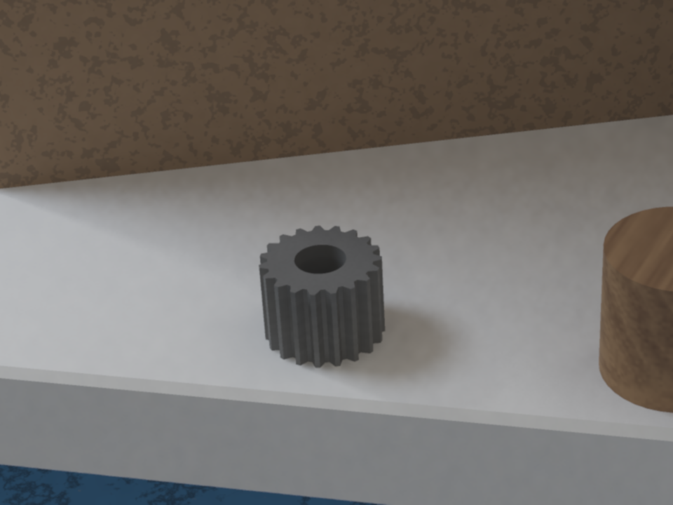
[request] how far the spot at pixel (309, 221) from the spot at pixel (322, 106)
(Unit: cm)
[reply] 3.7 cm
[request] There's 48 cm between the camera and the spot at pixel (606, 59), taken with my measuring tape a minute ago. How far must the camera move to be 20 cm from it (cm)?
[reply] 28 cm
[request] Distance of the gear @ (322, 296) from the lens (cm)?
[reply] 39.7 cm
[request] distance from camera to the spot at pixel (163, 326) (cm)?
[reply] 42.2 cm
